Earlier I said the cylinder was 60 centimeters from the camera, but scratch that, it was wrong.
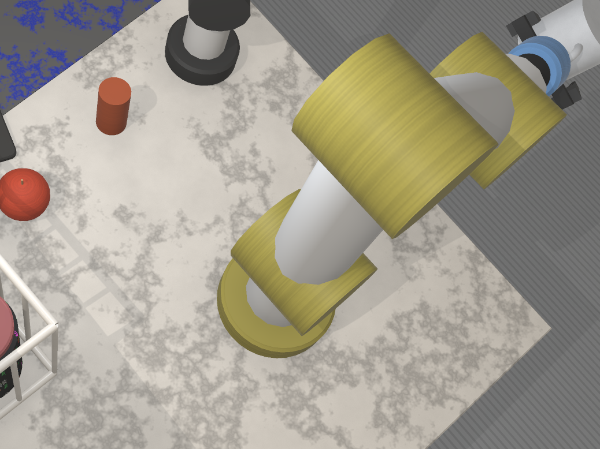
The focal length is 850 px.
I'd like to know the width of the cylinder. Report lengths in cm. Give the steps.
Distance: about 104.1 cm
Edge pixels: (97, 104), (128, 107)
Size in the image = sqrt((128 - 97)^2 + (107 - 104)^2) = 31 px
Real size = distance * size in the image / focal length = 104.1 * 31 / 850 = 3.8 cm
